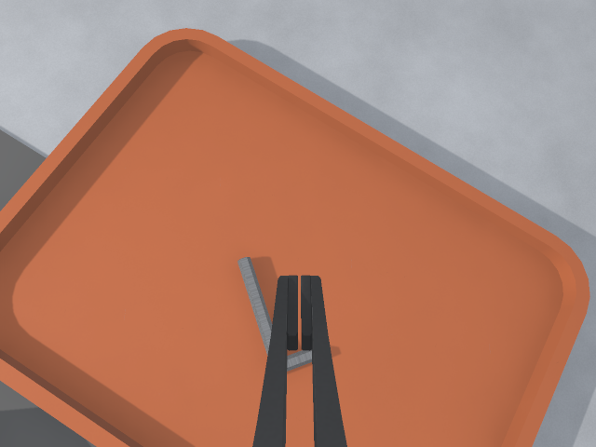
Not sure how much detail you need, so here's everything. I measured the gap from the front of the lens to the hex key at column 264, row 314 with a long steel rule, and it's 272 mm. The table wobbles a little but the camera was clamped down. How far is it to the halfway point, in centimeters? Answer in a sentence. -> That comes to 13.6 cm.
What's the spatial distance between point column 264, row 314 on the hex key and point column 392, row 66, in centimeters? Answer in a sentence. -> It comes to 21 cm.
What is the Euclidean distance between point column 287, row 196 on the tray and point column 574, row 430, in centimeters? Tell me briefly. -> Straight line: 23.5 cm.
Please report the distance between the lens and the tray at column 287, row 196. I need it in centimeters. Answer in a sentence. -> The camera is 30.1 cm from the tray at column 287, row 196.
